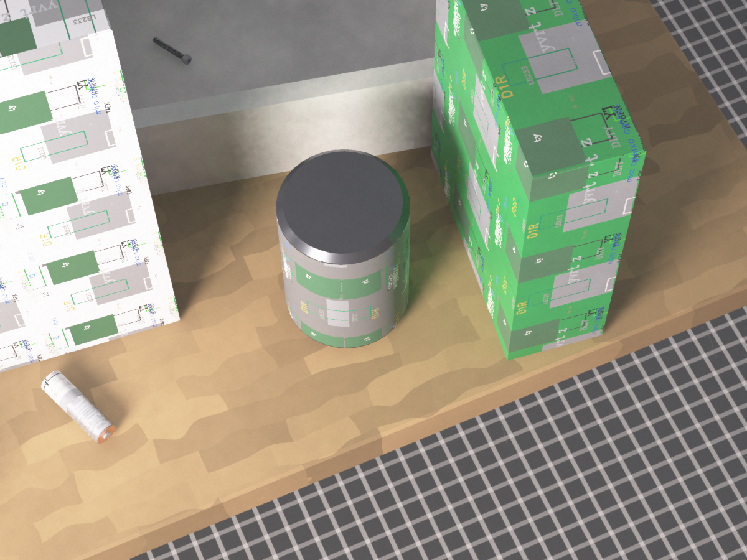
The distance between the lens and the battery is 0.981 m.
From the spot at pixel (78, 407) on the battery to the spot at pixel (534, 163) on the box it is 0.316 m.
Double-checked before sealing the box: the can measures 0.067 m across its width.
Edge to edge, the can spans 0.067 m.
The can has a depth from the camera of 0.857 m.
